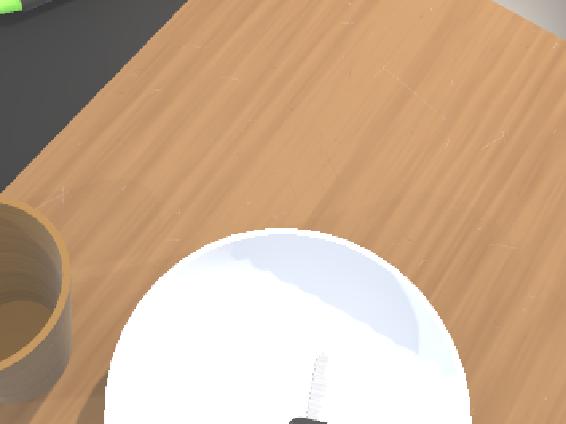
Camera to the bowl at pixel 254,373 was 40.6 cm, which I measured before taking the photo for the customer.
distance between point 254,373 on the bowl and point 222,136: 13.5 cm
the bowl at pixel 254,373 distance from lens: 40.6 cm
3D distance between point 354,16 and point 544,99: 12.7 cm
